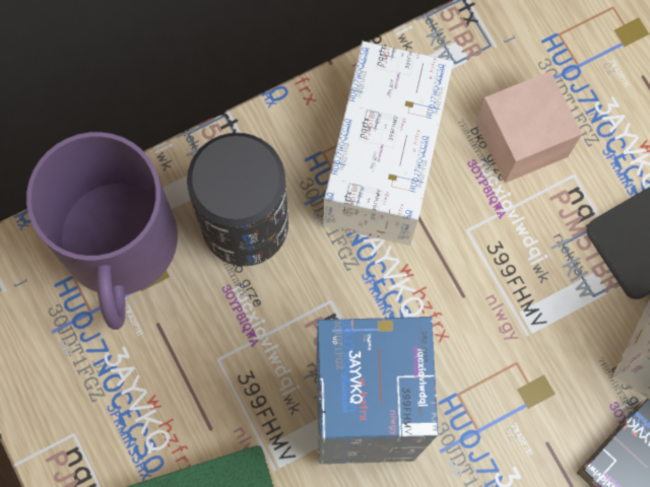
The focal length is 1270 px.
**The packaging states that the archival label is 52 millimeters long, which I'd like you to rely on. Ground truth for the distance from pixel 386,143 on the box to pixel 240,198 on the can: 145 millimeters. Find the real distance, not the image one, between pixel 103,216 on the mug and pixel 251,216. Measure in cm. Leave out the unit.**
20

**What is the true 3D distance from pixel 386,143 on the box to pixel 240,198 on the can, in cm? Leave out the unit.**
14.5

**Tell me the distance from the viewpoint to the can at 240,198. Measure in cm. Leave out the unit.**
98.7

